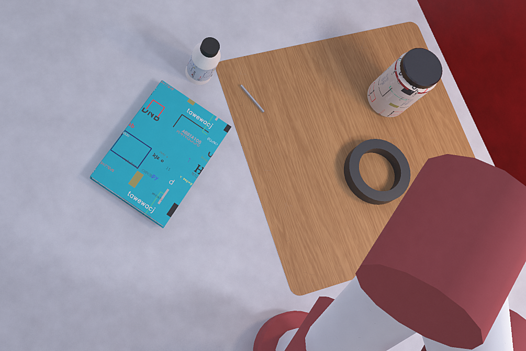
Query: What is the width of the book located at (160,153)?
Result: roughly 14 cm
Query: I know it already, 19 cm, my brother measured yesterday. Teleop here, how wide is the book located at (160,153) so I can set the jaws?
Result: 19 cm
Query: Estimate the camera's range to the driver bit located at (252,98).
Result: roughly 160.9 cm
